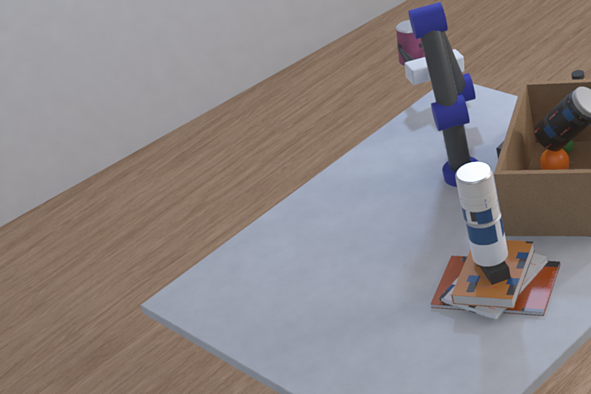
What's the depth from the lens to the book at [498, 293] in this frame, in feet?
Approximately 8.4 feet
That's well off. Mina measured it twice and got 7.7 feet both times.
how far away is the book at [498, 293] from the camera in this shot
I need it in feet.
7.7 feet
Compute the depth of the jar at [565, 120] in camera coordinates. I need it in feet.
Approximately 8.4 feet
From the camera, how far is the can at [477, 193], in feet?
Approximately 7.5 feet
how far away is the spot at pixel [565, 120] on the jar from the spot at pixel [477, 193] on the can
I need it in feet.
Approximately 1.3 feet
